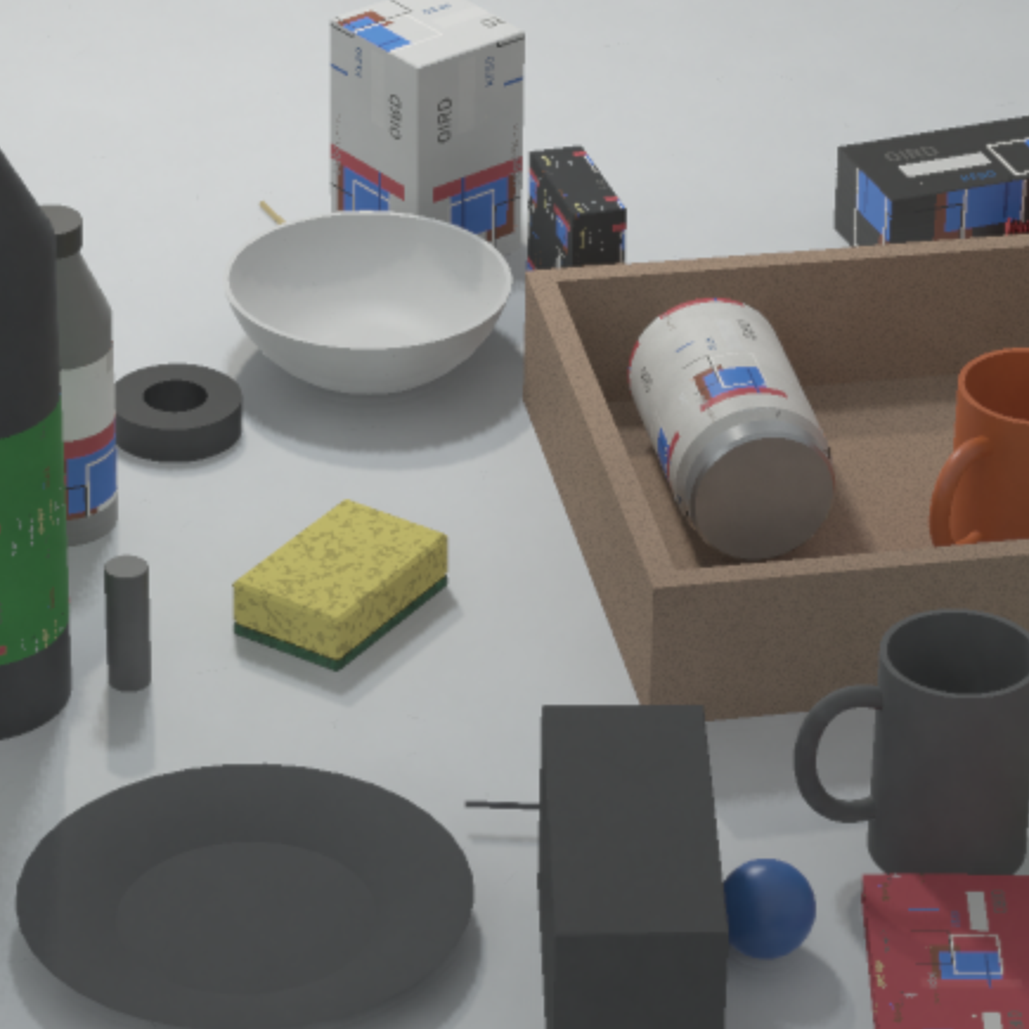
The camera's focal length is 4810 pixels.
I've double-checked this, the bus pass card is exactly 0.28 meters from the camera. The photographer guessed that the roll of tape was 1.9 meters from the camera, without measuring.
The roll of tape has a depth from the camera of 2.37 meters.
